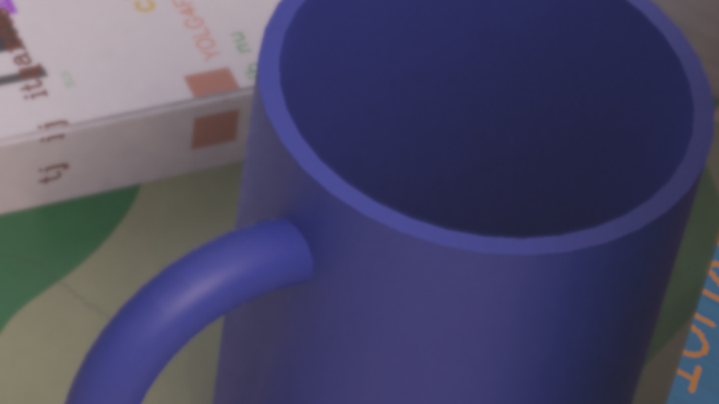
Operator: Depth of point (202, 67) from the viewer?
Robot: Somewhere near 47.6 centimetres.
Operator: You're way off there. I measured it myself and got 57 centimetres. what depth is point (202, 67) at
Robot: It's 57 centimetres.
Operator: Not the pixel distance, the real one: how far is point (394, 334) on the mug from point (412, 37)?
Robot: I get 7.2 centimetres.
